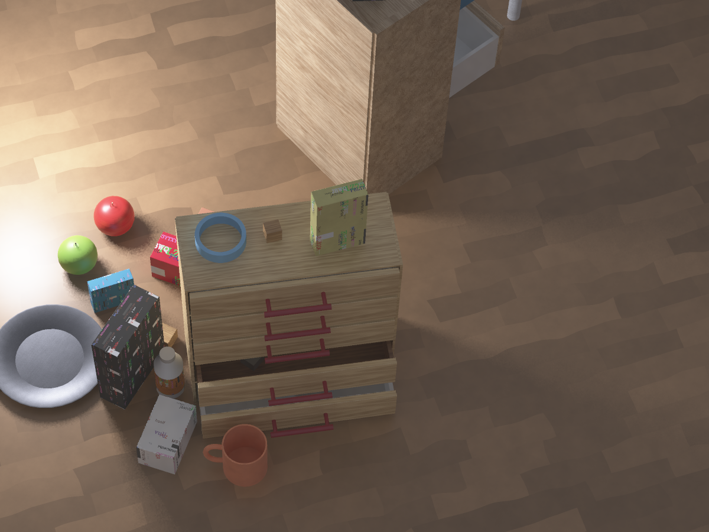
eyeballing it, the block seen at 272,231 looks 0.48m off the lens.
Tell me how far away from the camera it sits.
Looks like 3.42m.

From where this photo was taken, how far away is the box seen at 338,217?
Approximately 3.35m.

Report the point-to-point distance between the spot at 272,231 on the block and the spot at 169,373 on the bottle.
Estimated: 0.42m.

